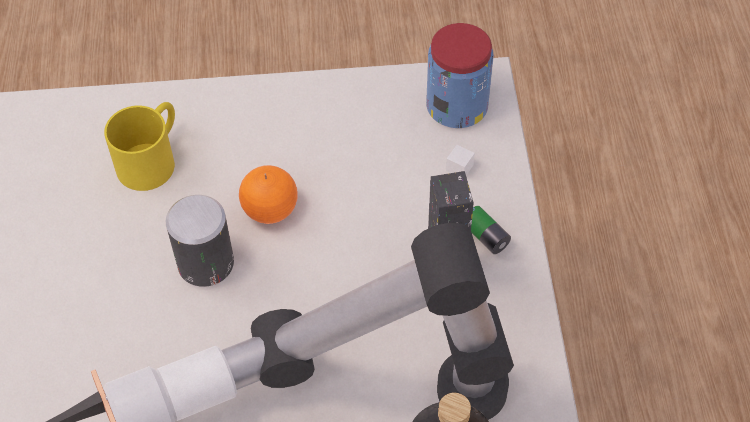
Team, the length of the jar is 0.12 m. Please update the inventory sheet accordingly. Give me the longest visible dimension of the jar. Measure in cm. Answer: 12cm
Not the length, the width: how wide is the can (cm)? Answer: 6cm
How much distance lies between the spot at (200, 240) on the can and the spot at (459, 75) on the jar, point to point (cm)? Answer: 33cm
